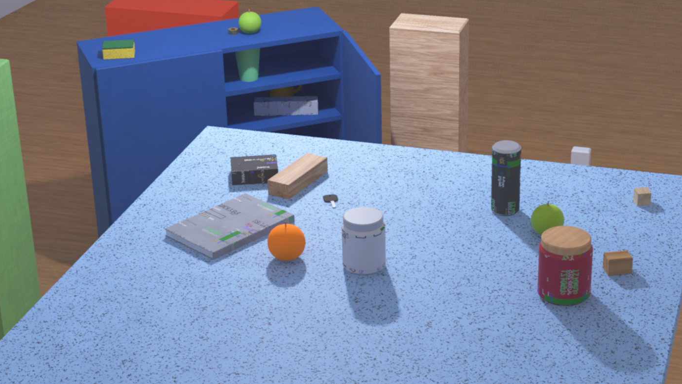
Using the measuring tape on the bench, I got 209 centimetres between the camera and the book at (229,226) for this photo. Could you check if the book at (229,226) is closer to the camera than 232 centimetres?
Yes.
